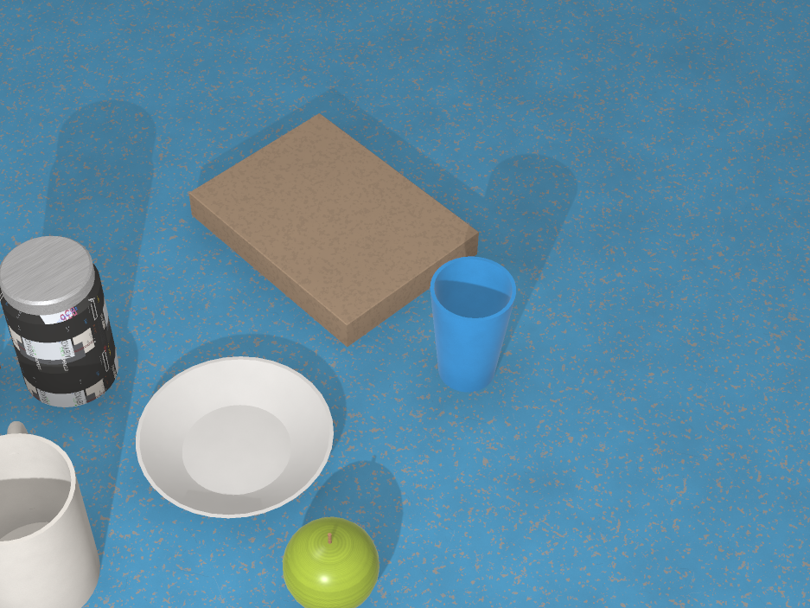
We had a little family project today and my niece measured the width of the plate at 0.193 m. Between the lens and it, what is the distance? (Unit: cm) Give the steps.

True span ~ 19.3 cm (from the question)
Opposite edges: (136, 437), (332, 437)
Span in pixels = 332 - 136 = 196 px
Focal length ~ 1440 px
Depth = focal length * true span / span in pixels = 1440 * 19.3 / 196 = 141.8 cm
